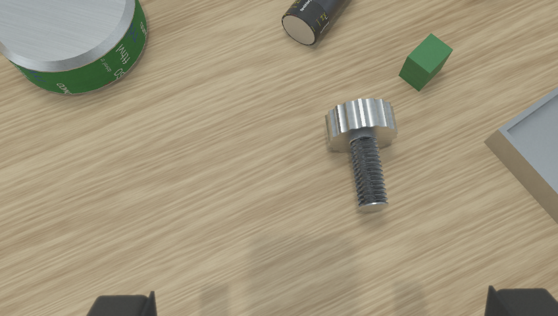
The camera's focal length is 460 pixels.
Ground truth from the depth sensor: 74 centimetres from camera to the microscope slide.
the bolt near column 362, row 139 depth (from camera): 25 centimetres
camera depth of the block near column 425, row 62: 27 centimetres
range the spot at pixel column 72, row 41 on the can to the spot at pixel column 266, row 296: 18 centimetres
